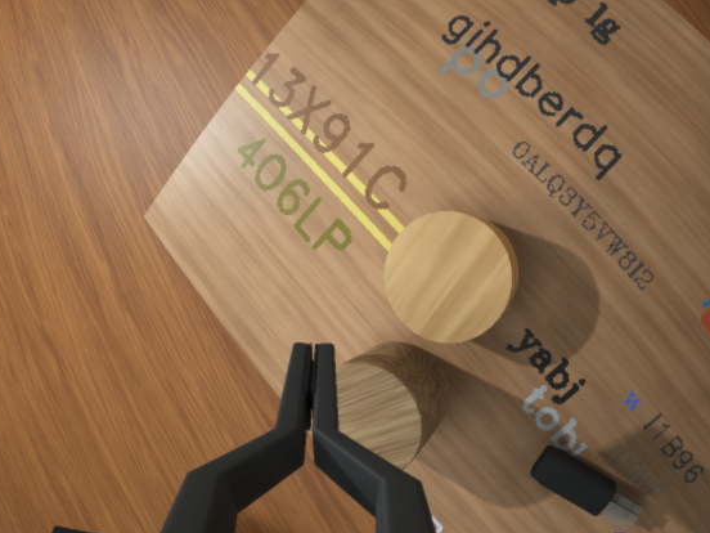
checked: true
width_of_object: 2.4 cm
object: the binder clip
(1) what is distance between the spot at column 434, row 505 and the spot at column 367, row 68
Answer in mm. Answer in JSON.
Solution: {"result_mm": 191}
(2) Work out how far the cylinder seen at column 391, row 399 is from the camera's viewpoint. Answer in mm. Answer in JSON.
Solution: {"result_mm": 175}
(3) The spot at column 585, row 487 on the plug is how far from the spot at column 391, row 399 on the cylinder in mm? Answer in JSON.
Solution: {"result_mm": 85}
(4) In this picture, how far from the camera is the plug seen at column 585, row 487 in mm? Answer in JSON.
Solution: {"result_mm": 175}
